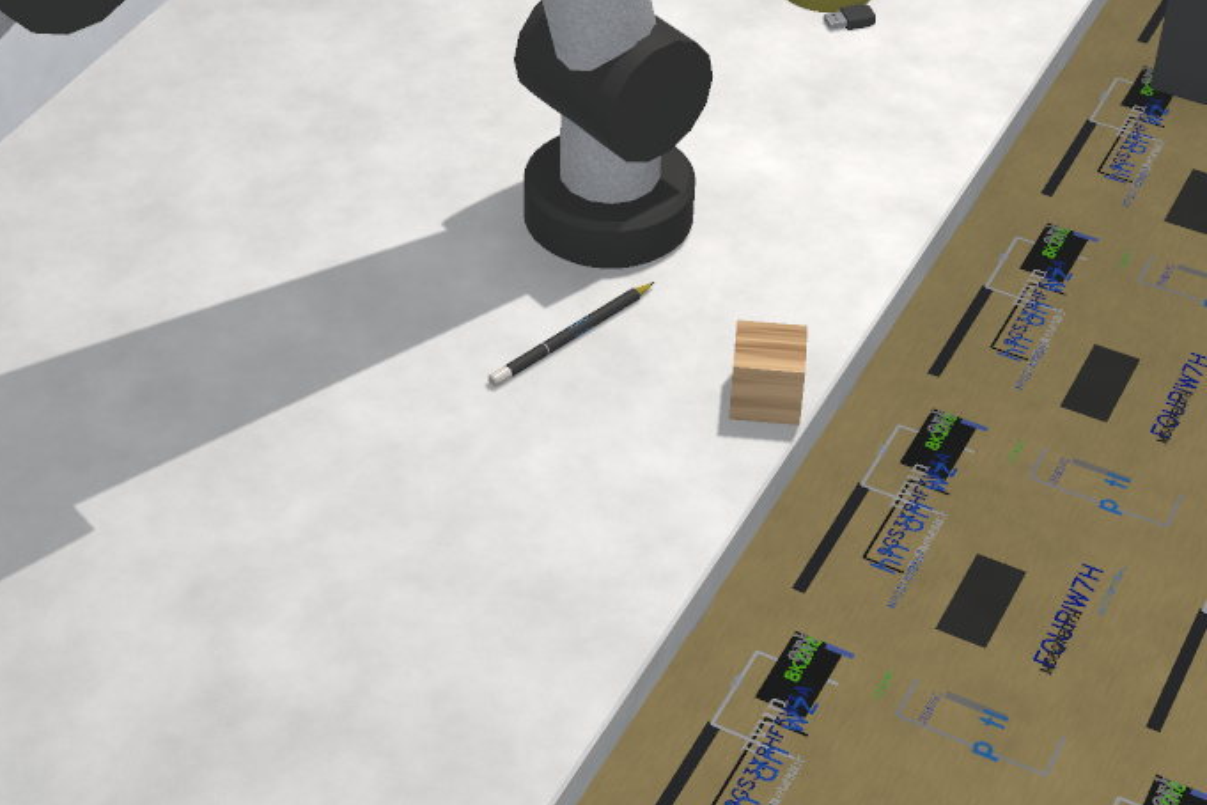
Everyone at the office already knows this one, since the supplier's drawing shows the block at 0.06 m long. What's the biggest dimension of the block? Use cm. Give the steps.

Real span = 6.0 cm (your figure)
So the length is 6.0 cm.
